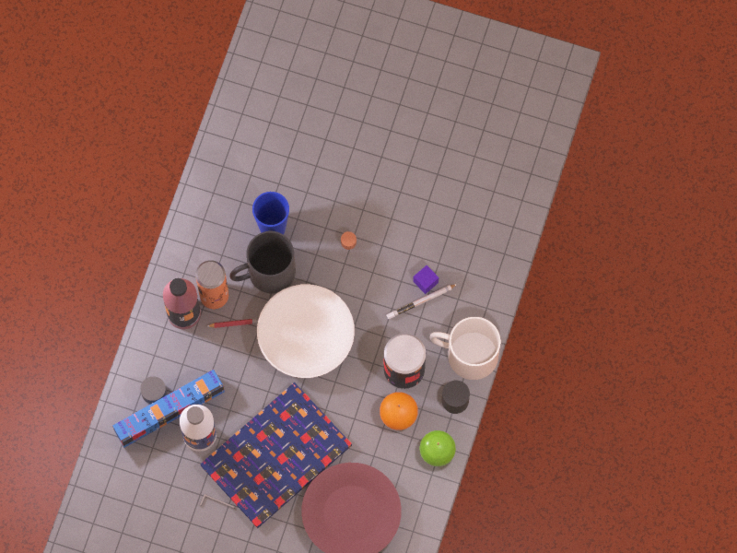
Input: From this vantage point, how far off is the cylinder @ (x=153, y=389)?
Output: 17 ft
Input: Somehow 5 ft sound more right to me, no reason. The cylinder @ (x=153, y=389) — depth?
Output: 17 ft
